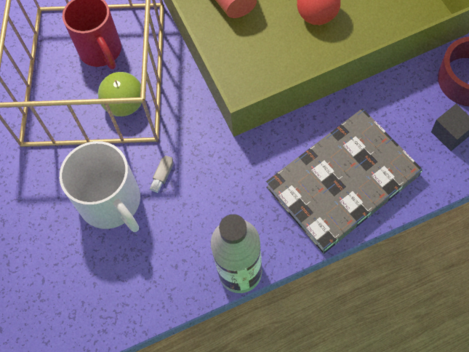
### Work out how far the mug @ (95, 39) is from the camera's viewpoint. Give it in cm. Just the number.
103

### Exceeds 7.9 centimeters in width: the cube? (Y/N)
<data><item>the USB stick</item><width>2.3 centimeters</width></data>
N

